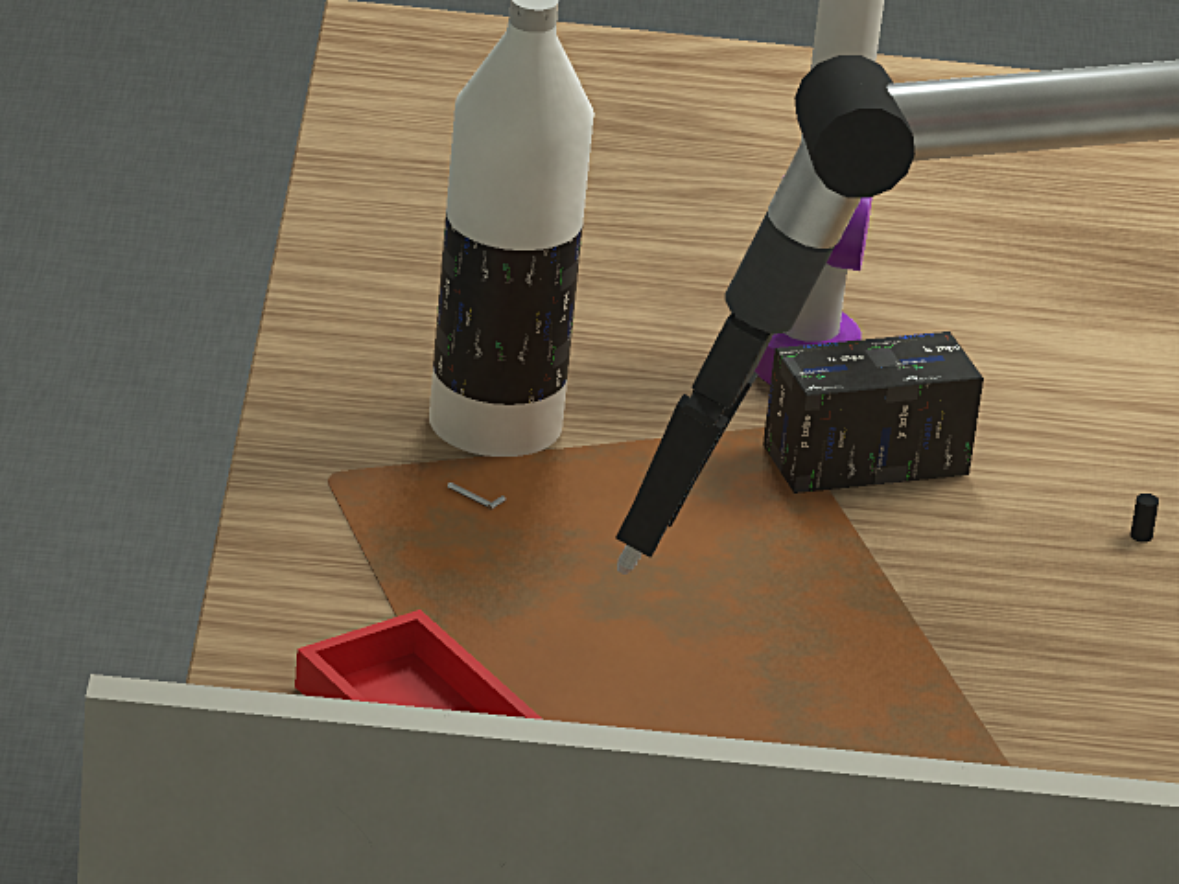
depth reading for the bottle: 320 cm
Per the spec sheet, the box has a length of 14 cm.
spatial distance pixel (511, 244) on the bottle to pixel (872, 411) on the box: 26 cm
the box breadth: 10 cm
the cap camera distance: 329 cm
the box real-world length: 14 cm
